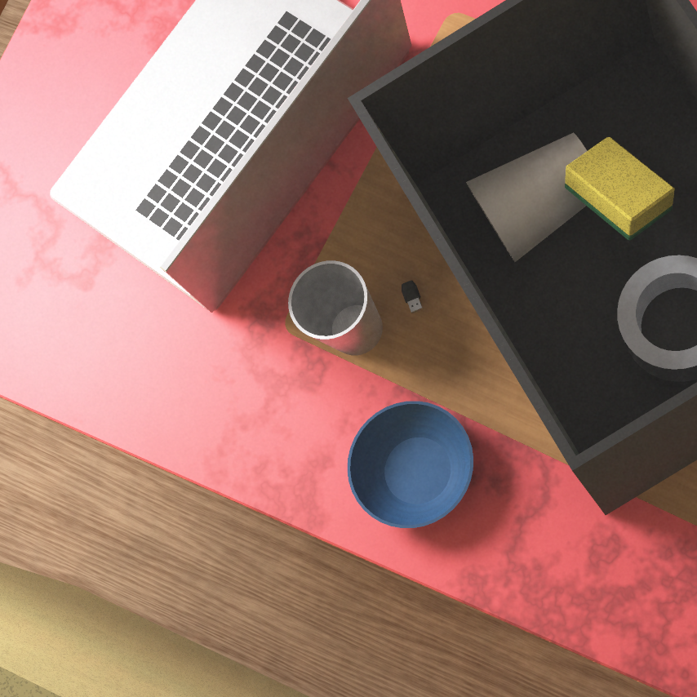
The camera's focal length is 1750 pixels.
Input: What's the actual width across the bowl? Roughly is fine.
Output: I'd estimate 12 cm.
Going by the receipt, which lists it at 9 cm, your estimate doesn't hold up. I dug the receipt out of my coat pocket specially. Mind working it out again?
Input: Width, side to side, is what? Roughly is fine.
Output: 9 cm
